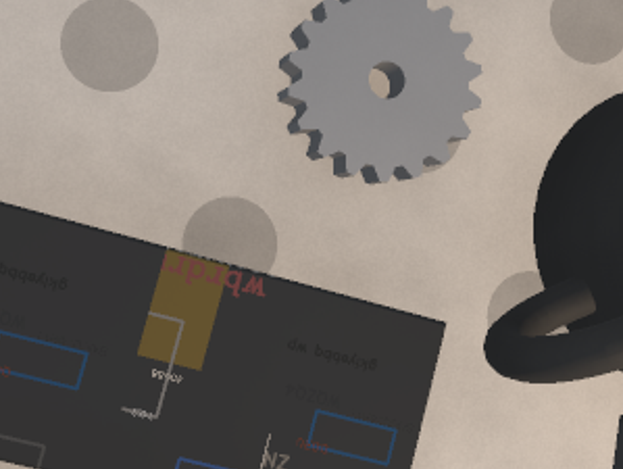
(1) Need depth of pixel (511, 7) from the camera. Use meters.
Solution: 0.33m.
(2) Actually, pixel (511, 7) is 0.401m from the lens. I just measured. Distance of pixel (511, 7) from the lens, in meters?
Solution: 0.401m.
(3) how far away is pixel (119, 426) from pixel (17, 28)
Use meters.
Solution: 0.126m.
